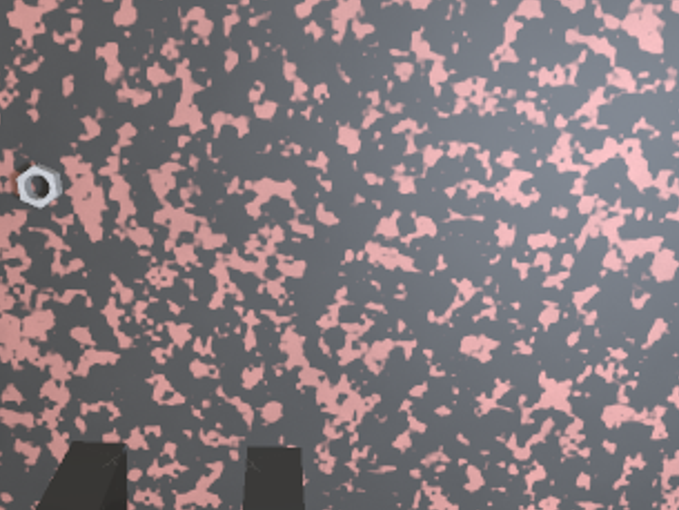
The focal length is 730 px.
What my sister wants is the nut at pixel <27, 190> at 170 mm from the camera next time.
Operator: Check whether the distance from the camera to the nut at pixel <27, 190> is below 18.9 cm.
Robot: No.
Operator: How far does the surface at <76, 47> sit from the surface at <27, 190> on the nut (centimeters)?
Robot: 5.1 cm.
